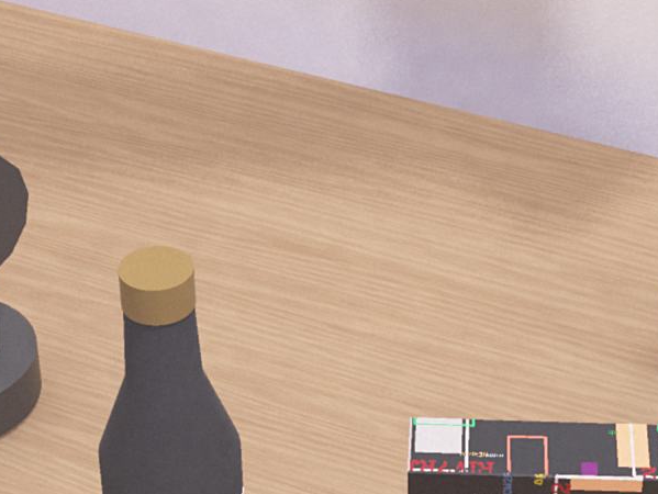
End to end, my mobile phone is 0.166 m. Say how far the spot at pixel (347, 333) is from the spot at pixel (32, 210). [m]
about 0.223 m
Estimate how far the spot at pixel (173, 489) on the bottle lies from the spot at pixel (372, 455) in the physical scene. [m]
about 0.245 m
